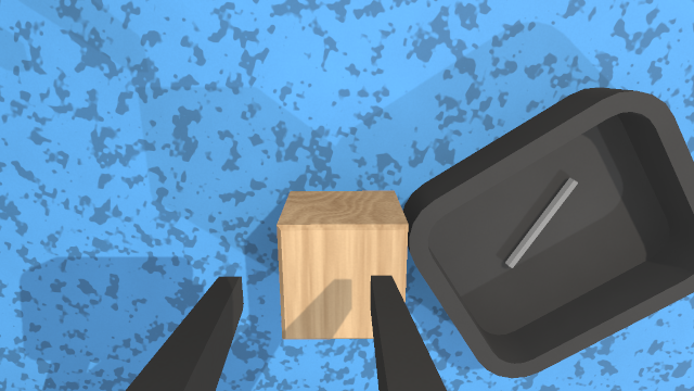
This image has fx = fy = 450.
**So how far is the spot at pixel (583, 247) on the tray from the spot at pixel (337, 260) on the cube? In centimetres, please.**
Approximately 11.2 centimeters.

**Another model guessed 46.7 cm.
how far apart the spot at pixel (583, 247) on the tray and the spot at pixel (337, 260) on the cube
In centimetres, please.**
Straight line: 11.2 centimeters.

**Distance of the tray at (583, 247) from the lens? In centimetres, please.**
19.1 centimeters.

